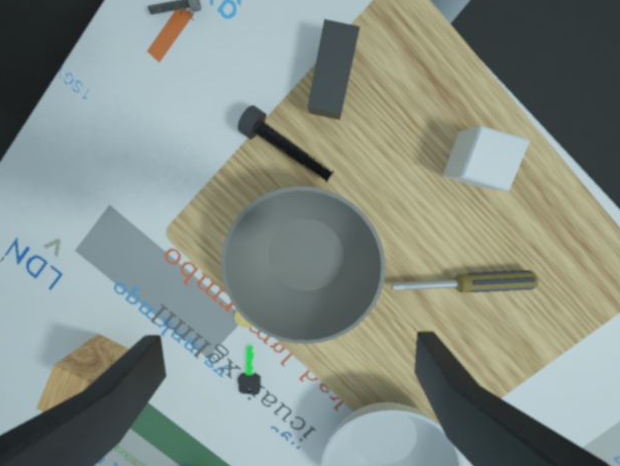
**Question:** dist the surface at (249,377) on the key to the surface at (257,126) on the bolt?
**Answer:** Approximately 222 millimetres.

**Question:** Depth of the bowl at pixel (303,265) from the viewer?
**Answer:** Its depth is about 248 millimetres.

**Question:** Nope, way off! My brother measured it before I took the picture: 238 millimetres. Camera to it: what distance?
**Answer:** That's 238 millimetres.

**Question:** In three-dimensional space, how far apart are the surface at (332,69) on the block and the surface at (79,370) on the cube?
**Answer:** I get 289 millimetres.

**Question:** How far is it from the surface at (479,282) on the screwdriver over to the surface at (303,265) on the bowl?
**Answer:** It comes to 135 millimetres.

